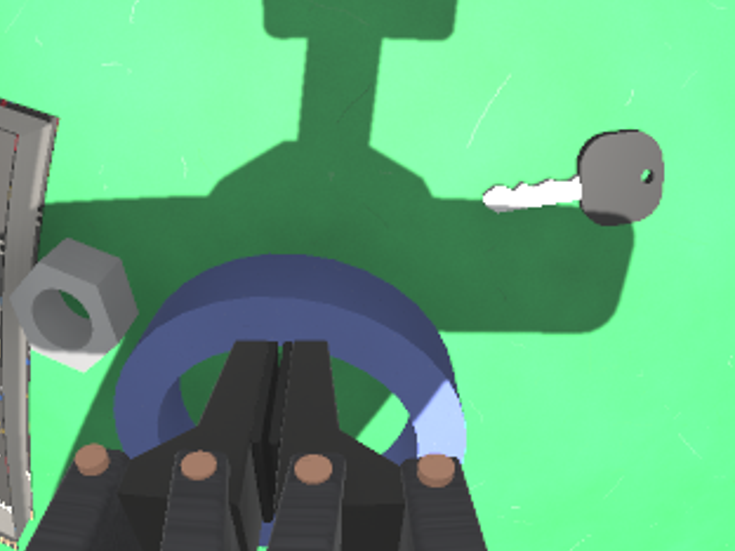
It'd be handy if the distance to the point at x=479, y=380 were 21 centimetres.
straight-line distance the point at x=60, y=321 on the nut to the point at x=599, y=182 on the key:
16 centimetres
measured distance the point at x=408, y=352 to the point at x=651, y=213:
8 centimetres
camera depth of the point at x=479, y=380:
16 centimetres
